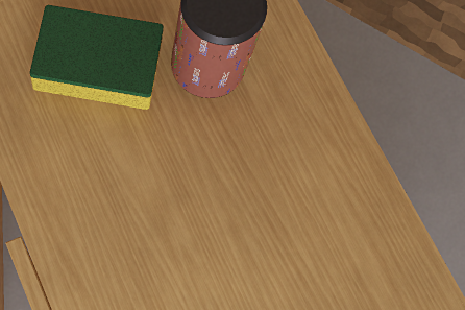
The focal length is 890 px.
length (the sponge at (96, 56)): 10 cm
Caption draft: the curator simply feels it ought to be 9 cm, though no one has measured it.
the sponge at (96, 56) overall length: 10 cm
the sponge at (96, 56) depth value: 75 cm
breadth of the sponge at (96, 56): 7 cm
